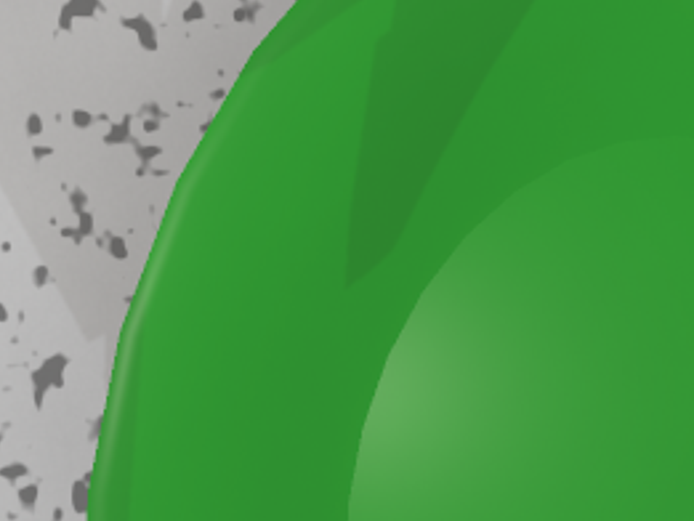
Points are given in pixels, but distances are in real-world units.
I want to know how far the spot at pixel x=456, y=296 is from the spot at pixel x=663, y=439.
roughly 48 mm
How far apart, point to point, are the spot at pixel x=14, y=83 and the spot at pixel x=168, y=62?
roughly 24 mm
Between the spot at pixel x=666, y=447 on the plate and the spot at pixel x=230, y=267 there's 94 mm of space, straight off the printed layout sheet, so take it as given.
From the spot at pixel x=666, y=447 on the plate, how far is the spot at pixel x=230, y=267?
94 mm
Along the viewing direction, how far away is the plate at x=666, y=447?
roughly 241 mm
